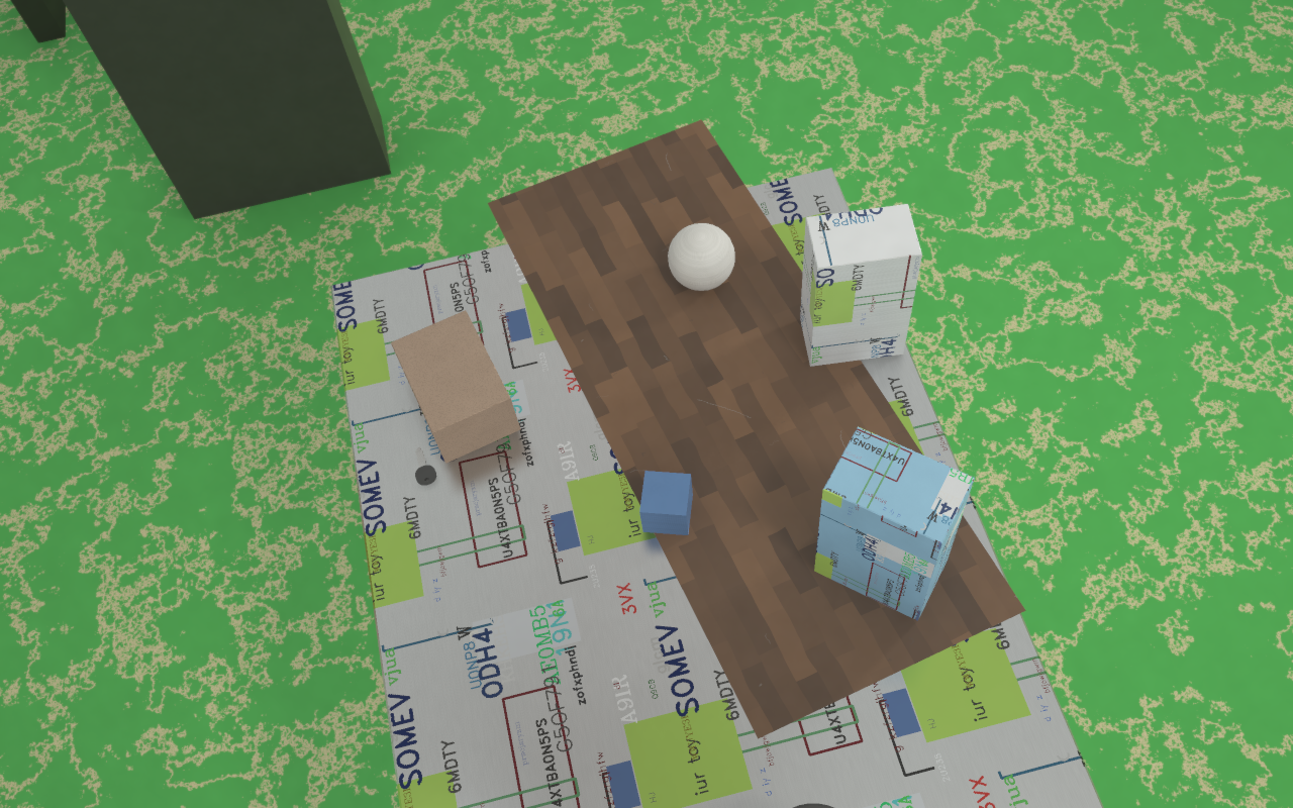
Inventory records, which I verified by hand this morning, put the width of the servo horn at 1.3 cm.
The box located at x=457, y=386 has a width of 7.6 cm.
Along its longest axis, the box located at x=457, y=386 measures 12.6 cm.
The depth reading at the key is 117 cm.
